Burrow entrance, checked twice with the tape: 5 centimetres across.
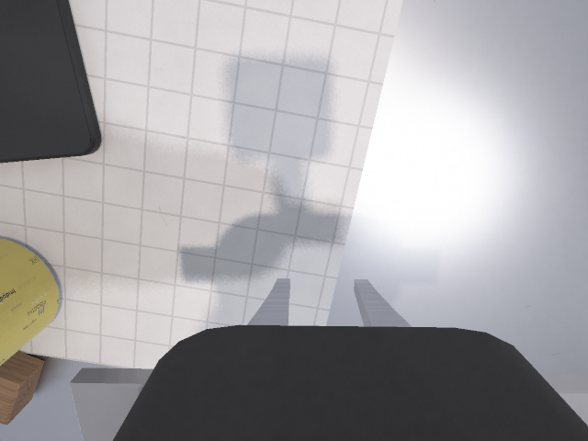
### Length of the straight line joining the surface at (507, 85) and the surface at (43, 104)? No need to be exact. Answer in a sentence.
They're about 23 centimetres apart.

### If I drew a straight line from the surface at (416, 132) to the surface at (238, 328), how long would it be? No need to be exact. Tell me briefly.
Estimated: 15 centimetres.

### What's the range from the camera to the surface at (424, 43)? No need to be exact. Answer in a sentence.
It's roughly 17 centimetres from the lens.

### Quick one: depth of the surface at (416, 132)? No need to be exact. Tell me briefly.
Roughly 18 centimetres.

